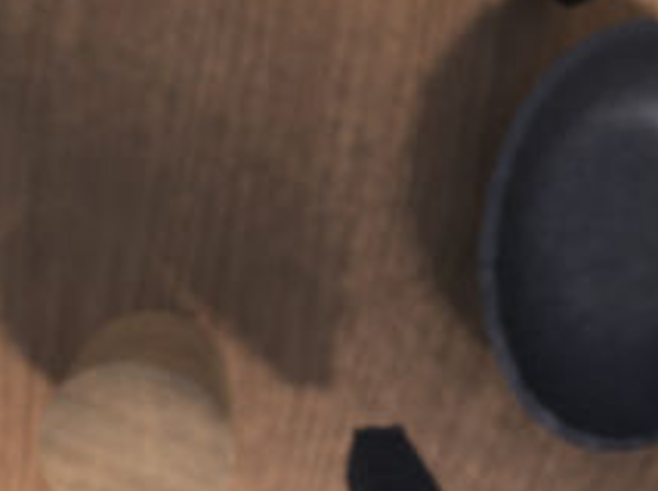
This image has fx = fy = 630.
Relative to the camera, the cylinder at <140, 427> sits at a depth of 9.5 cm.
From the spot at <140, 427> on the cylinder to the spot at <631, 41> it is 11.8 cm.
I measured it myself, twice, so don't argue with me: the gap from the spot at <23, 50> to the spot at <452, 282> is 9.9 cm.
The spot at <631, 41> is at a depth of 11.2 cm.
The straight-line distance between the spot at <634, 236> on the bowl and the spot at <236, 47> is 9.6 cm.
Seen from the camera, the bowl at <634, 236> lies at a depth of 13.3 cm.
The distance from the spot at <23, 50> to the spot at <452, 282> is 9.9 cm.
